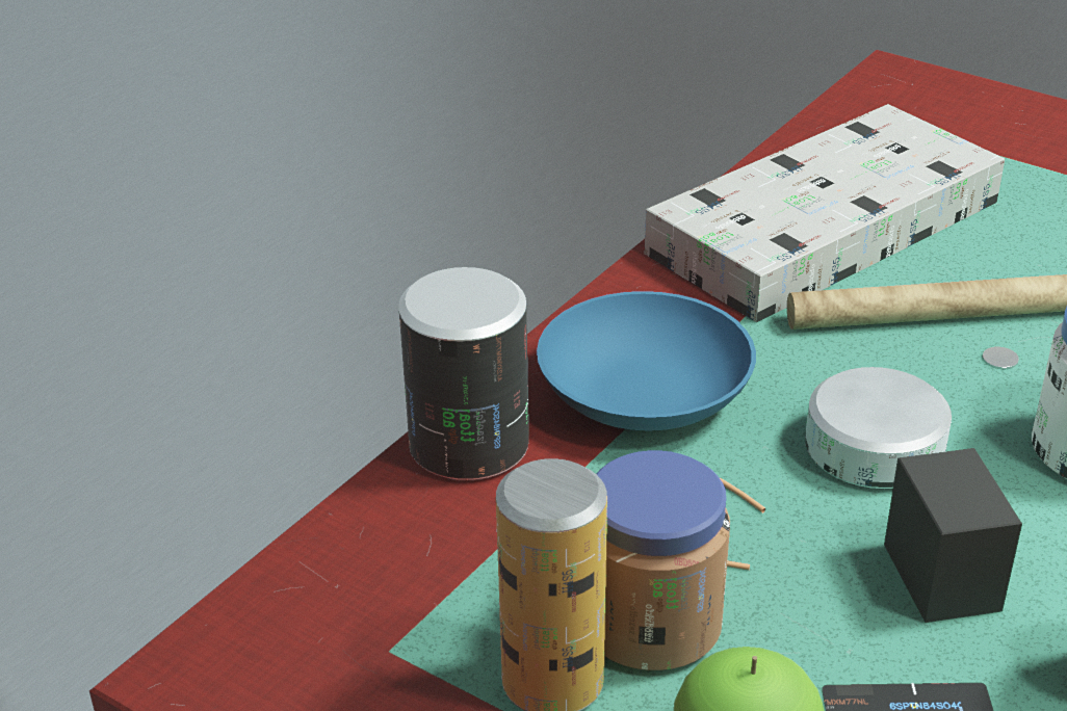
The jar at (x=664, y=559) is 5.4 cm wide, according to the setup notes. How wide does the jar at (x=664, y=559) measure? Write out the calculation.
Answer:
True size = 5.4 cm (your figure)
Answer: 5.4 cm
